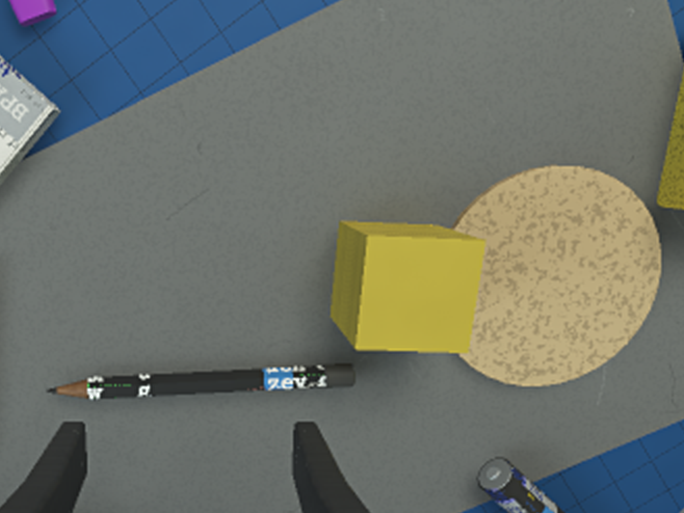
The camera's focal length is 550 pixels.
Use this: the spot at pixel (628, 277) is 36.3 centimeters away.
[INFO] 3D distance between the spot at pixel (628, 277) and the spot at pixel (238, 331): 22.6 centimeters
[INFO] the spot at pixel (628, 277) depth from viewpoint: 36.3 centimeters
